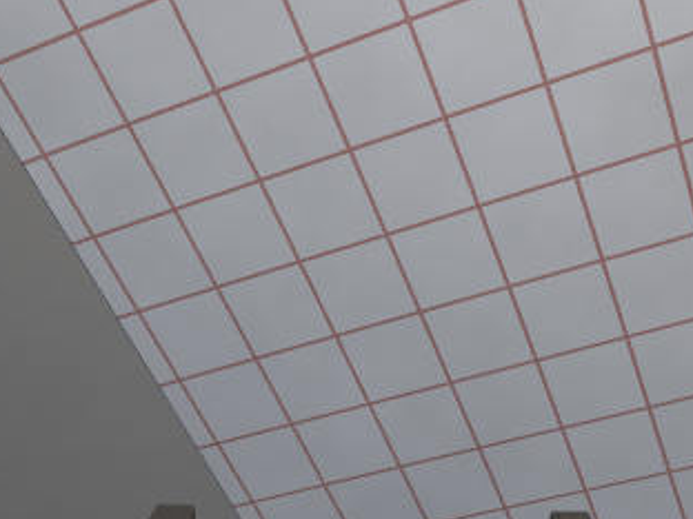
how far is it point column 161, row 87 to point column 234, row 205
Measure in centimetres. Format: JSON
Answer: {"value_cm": 4.7}
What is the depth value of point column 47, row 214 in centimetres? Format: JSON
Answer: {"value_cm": 108.6}
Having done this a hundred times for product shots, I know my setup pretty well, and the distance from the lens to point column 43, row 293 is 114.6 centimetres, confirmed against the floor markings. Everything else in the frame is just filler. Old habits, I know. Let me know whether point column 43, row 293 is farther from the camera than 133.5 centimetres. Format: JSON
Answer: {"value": false}
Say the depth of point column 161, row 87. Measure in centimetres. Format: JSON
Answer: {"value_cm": 35.1}
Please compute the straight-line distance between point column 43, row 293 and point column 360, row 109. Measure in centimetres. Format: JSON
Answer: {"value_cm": 87.2}
